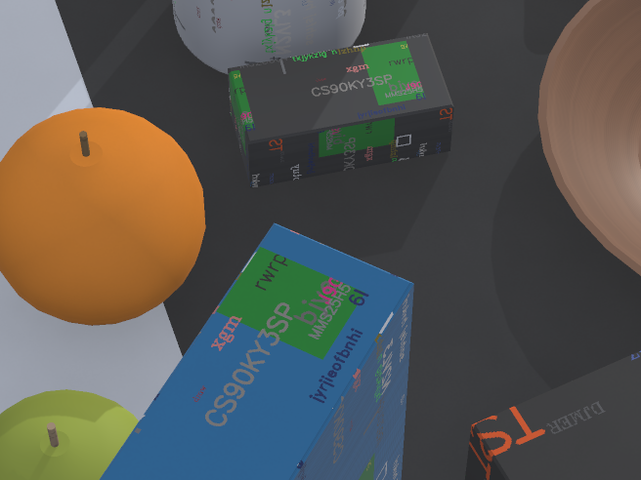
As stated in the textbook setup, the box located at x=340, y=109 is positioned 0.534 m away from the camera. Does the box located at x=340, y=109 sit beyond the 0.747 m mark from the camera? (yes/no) no
